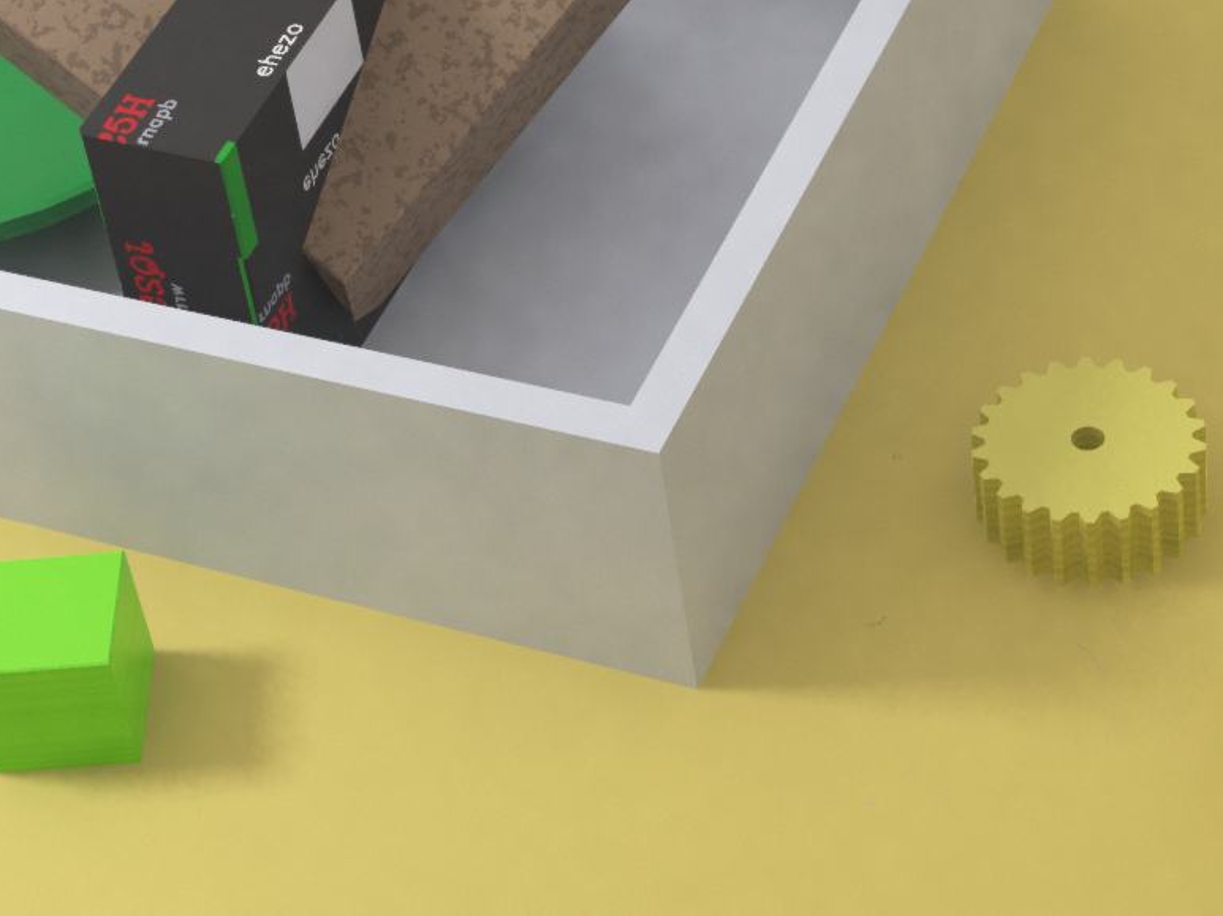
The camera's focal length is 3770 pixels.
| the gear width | 0.05 meters |
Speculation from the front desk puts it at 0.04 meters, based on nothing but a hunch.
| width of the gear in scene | 0.05 meters |
